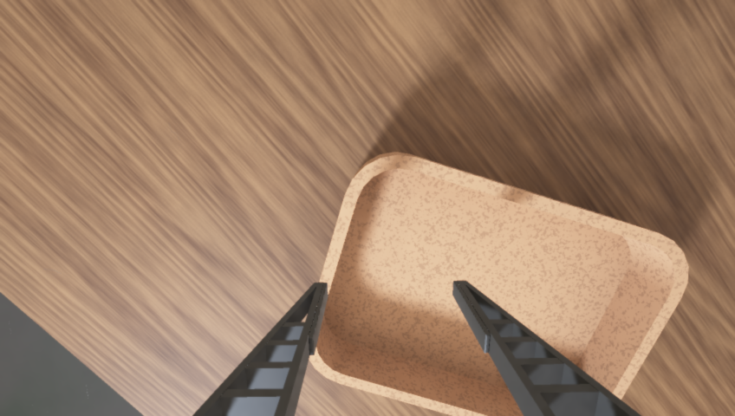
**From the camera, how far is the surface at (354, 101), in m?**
roughly 0.152 metres

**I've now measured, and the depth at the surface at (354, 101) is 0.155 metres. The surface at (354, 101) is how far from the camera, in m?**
0.155 metres

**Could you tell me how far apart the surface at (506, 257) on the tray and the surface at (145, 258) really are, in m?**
roughly 0.203 metres

